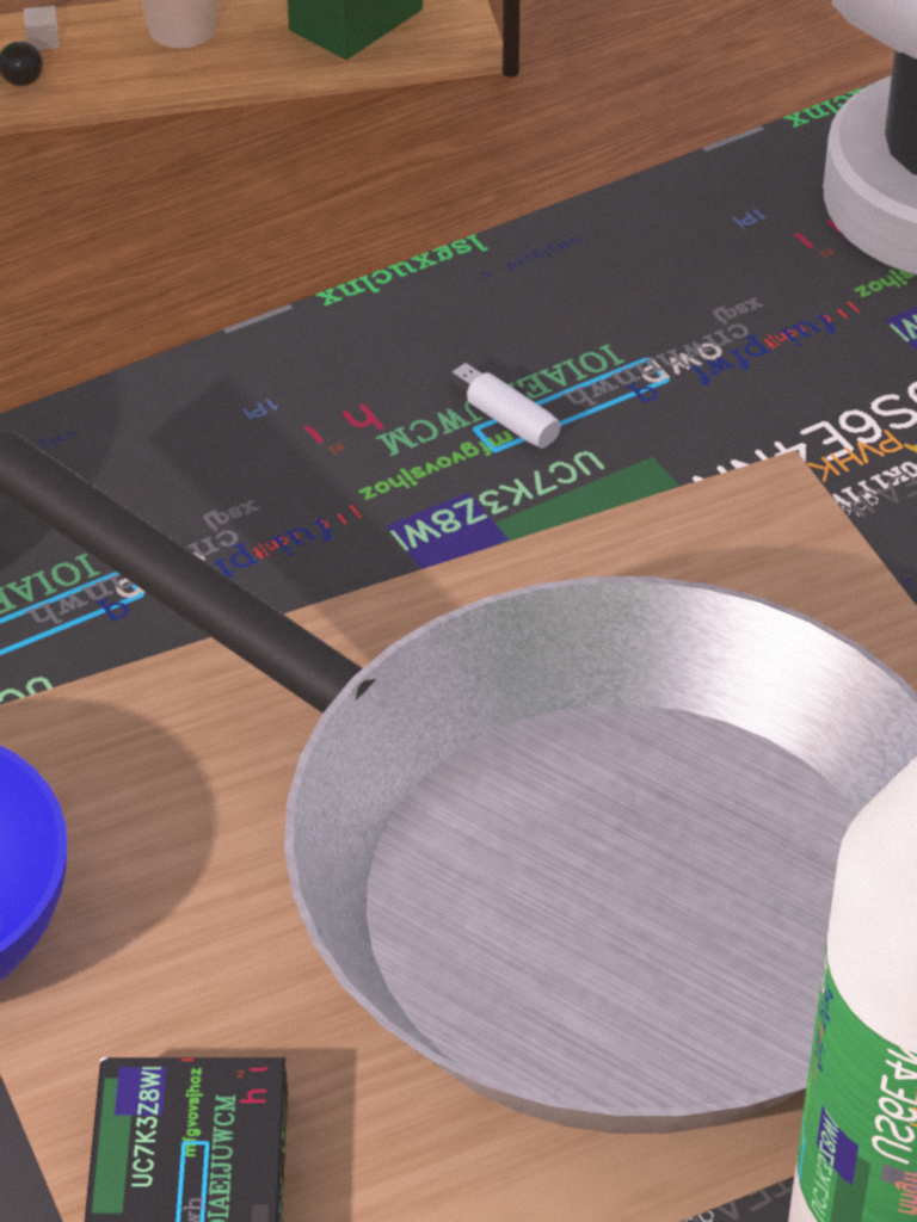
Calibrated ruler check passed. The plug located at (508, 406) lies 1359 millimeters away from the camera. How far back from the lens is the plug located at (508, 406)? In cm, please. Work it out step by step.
Depth = 135.9 cm (as stated)
Answer: 135.9 cm
